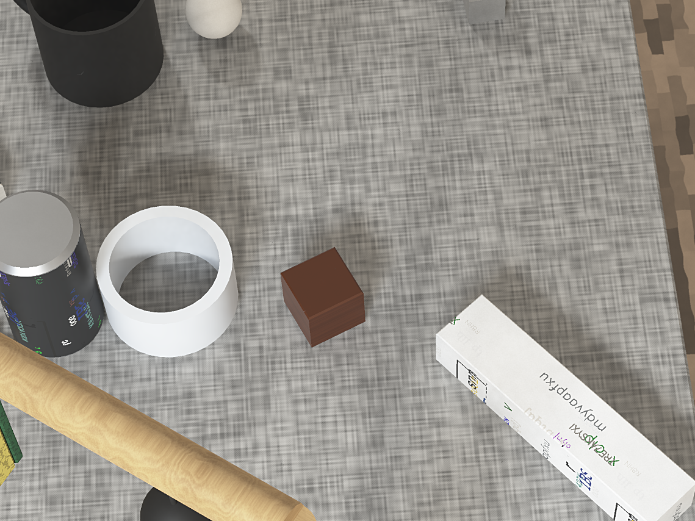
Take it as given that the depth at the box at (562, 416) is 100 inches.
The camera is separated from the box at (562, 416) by 100 inches.
